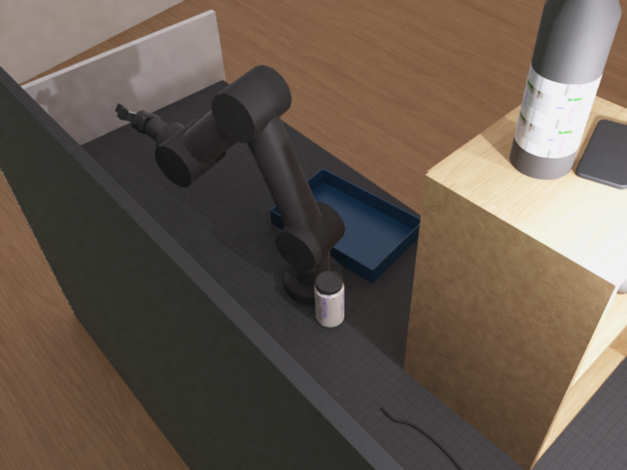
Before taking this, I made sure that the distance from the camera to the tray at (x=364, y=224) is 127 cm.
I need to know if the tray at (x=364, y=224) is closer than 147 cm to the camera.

Yes

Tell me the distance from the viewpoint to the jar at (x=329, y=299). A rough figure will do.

104 cm

